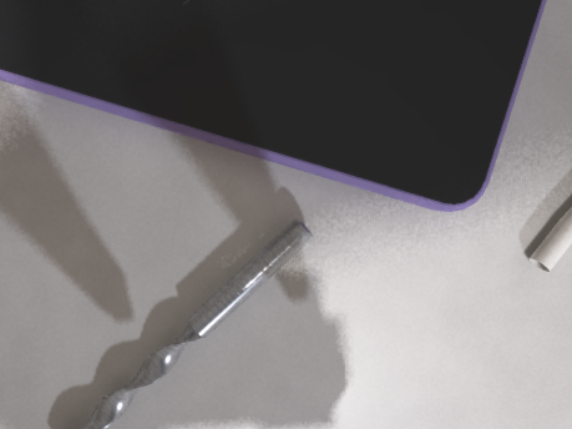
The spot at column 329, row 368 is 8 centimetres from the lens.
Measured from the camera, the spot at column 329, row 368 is 8 centimetres away.
